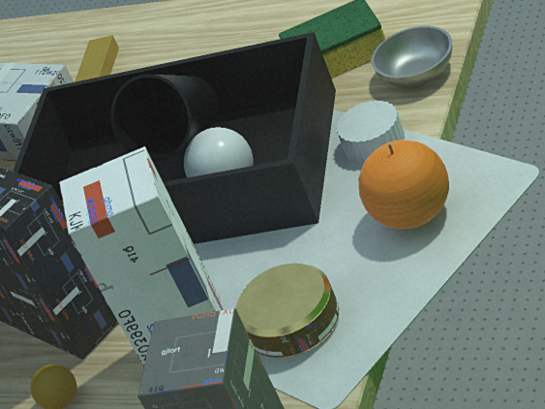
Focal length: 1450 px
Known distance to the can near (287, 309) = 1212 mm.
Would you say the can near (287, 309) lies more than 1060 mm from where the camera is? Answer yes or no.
yes
